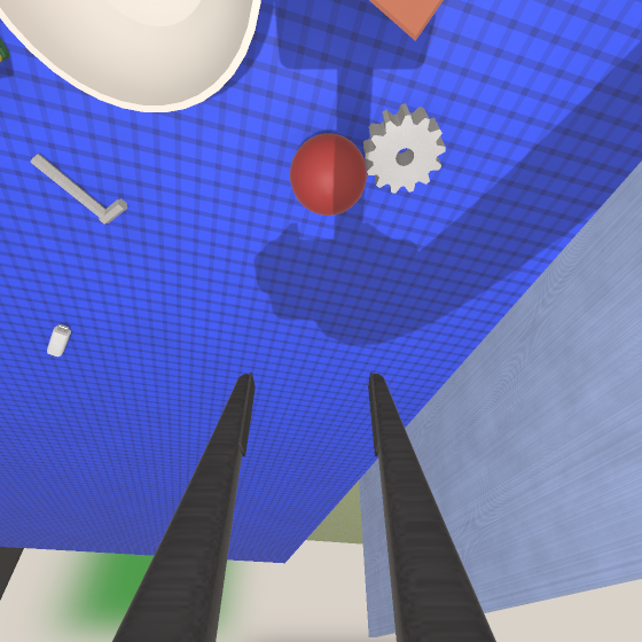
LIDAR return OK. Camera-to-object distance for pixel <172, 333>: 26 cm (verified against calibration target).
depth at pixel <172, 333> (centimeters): 26
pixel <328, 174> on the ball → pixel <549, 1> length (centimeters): 9.3
